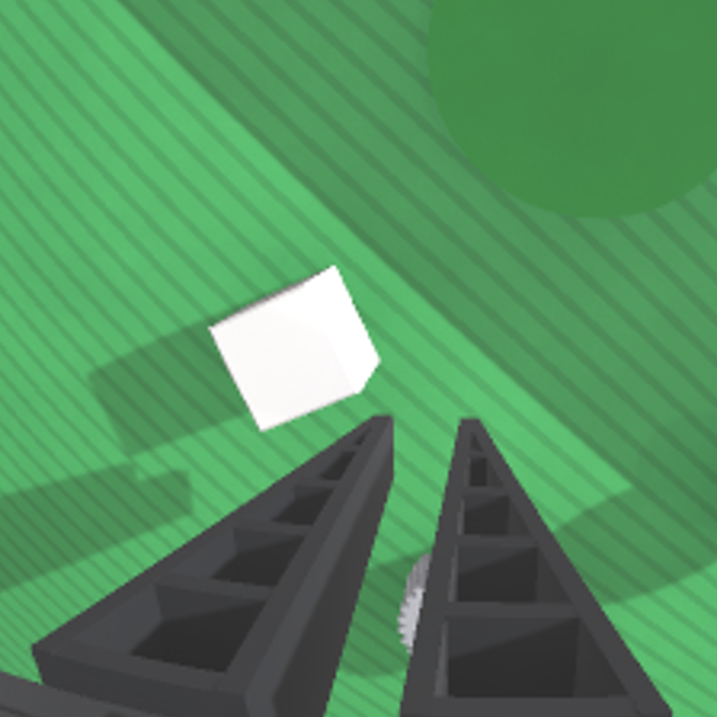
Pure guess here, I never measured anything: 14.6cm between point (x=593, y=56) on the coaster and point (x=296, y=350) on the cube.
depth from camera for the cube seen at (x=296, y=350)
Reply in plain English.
Along the camera's viewing axis, the cube seen at (x=296, y=350) is 18.8cm out.
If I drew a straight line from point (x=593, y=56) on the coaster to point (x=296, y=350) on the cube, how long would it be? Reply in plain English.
The direct distance between point (x=593, y=56) on the coaster and point (x=296, y=350) on the cube works out to 11.4cm.
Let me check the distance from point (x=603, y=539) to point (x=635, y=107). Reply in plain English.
From point (x=603, y=539) to point (x=635, y=107) it is 13.6cm.
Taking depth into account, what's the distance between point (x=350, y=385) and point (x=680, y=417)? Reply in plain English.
Measured point to point, point (x=350, y=385) and point (x=680, y=417) are 10.1cm apart.
